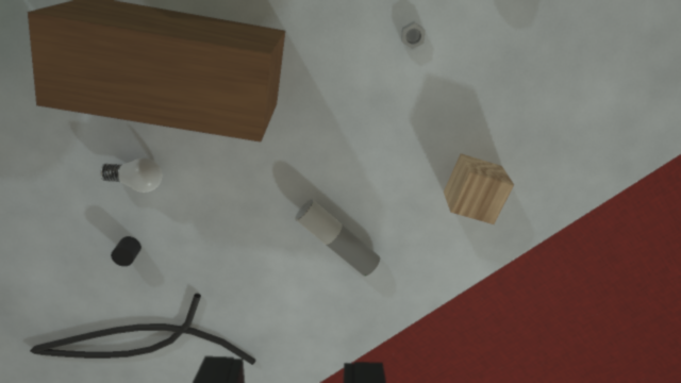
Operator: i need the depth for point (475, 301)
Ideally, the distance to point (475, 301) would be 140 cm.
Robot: 119.6 cm
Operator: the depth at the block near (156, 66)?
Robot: 25.2 cm
